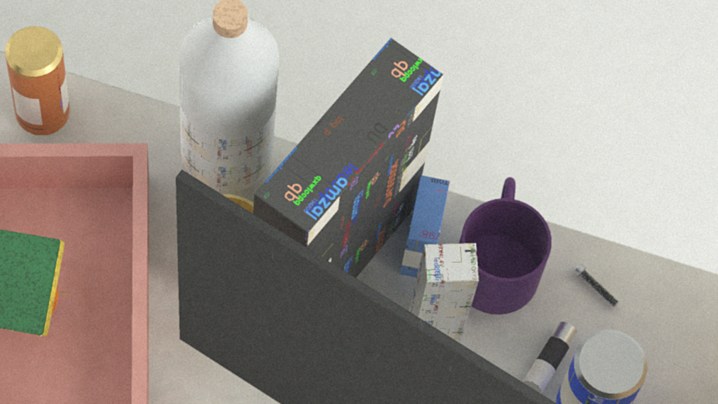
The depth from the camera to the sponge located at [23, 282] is 205 centimeters.
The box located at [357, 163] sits 191 centimeters from the camera.
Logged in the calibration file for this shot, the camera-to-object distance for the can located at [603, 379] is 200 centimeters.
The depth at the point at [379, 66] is 193 centimeters.
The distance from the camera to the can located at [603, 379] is 200 centimeters.
